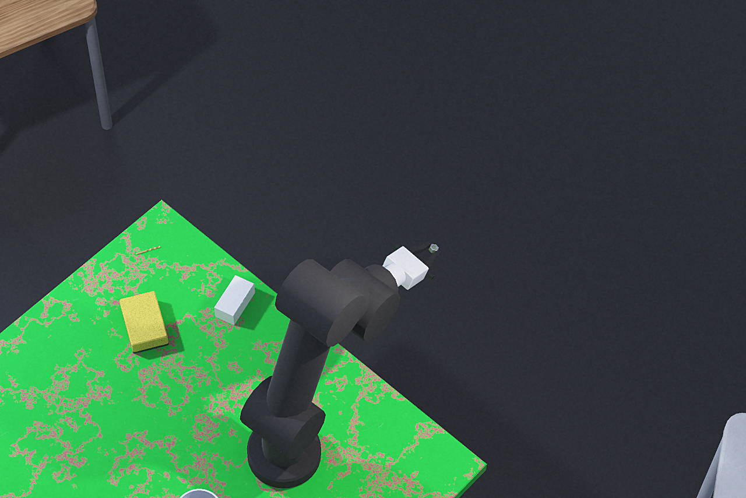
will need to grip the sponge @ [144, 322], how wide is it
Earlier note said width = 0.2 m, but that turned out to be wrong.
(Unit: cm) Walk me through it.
Depth ~ 343.4 cm
Opposite edges: (126, 327), (162, 317)
Span in the image = sqrt((162 - 126)**2 + (327 - 317)**2) = 37 px
Focal length ~ 1750 px
Actual span = depth * span in the image / focal length = 343.4 * 37 / 1750 = 7.3 cm
